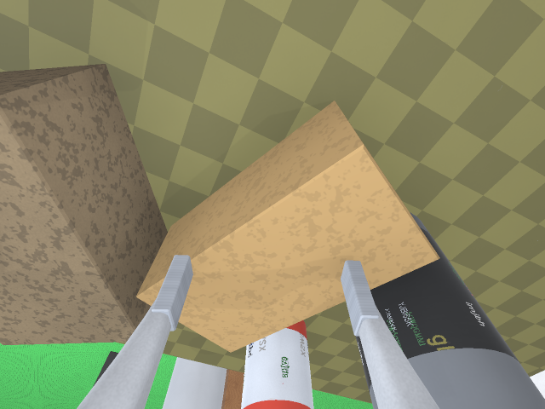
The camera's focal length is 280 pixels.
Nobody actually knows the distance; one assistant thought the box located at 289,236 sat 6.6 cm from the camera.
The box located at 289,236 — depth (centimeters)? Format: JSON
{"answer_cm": 11.1}
